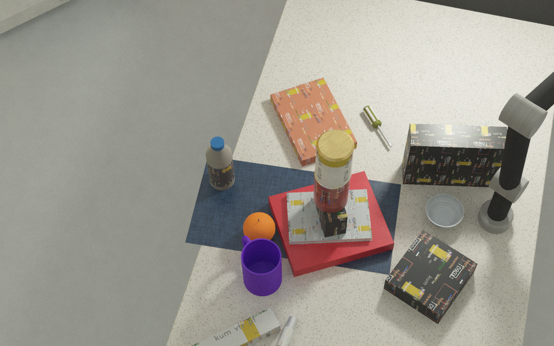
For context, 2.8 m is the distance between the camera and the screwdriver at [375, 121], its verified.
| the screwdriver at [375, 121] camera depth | 2.8 m |
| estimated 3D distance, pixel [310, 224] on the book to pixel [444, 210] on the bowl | 0.41 m |
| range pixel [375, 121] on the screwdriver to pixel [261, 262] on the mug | 0.59 m |
